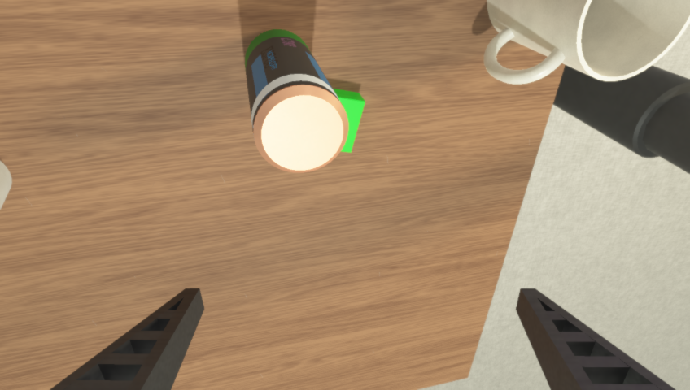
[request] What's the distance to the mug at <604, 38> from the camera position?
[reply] 31.8 centimetres
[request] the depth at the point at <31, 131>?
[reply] 31.6 centimetres
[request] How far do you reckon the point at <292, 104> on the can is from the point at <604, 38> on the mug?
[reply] 26.3 centimetres
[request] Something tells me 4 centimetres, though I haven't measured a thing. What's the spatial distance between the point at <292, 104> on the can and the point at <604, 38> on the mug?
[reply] 26.3 centimetres
